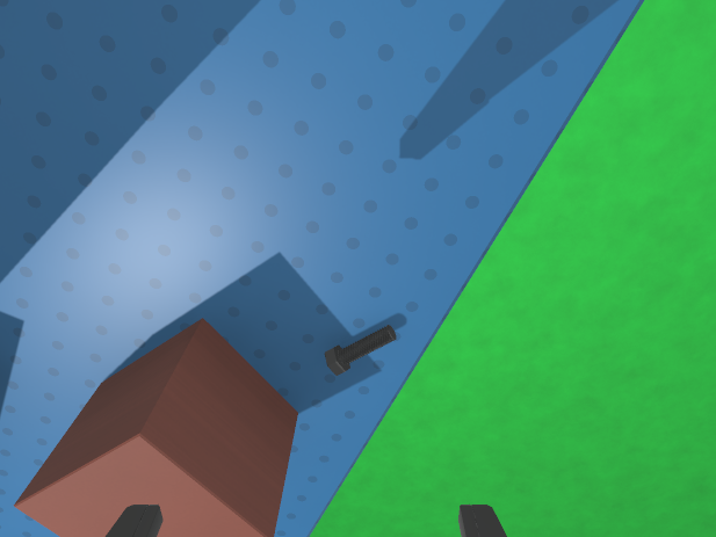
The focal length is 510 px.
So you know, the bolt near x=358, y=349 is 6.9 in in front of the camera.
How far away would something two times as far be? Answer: 13.8 in
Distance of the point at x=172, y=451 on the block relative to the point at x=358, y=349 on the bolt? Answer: 2.6 in
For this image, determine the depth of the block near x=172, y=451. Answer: 5.4 in
